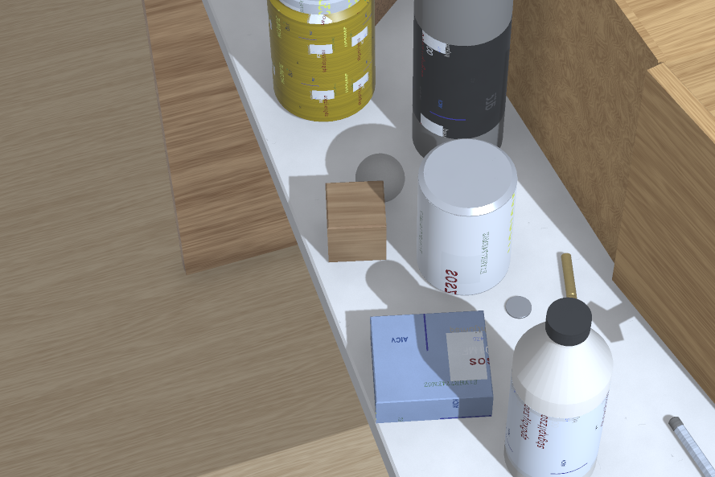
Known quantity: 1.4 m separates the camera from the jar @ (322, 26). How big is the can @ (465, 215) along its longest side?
approx. 0.12 m

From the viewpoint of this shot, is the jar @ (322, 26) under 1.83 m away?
yes

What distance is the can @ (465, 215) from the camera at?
approx. 1.31 m

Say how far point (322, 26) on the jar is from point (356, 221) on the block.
approx. 0.15 m

